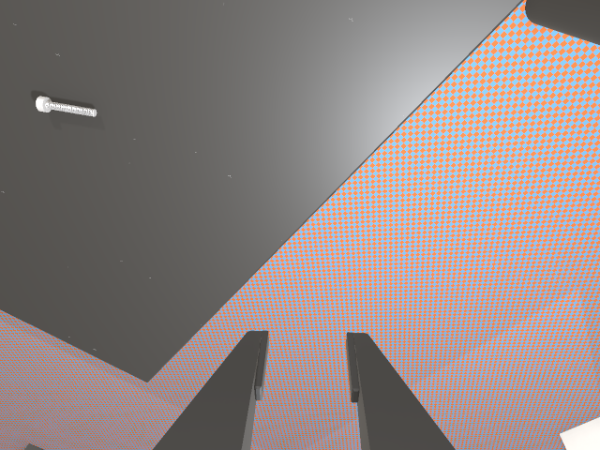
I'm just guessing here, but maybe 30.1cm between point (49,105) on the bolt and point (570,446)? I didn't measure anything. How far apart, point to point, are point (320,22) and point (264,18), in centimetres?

3.7cm

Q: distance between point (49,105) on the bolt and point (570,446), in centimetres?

209.8cm

